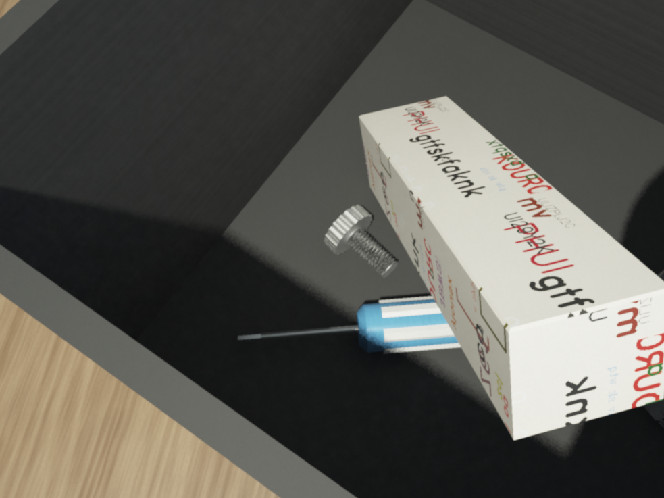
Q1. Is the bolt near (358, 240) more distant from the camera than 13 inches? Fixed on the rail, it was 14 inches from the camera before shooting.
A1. yes

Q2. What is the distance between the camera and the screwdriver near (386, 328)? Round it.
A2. 13 inches.

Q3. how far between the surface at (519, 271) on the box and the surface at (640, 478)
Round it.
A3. Straight line: 7 inches.

